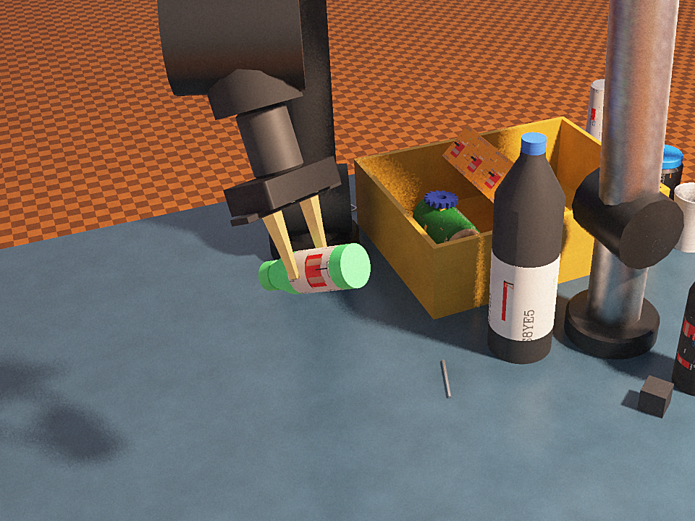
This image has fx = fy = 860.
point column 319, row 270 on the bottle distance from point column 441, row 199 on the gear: 57 cm
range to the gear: 135 cm
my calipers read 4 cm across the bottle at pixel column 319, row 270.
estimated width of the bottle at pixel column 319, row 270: 4 cm
